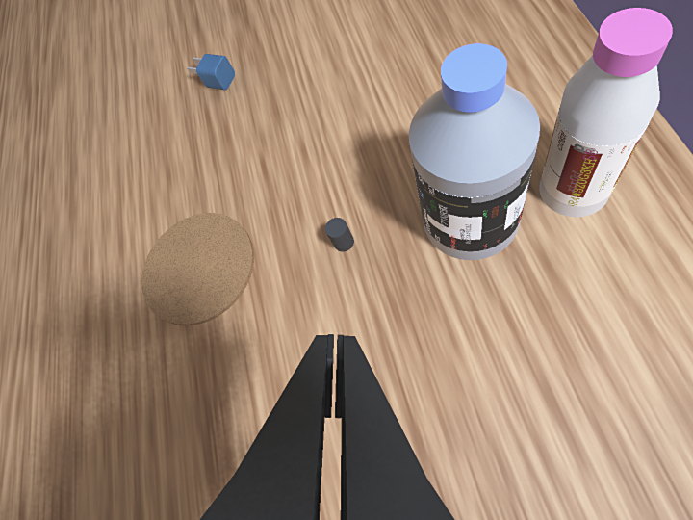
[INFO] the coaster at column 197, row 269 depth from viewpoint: 37.9 cm
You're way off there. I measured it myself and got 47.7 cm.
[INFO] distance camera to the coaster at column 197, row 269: 47.7 cm
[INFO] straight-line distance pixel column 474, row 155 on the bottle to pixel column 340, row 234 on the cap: 16 cm
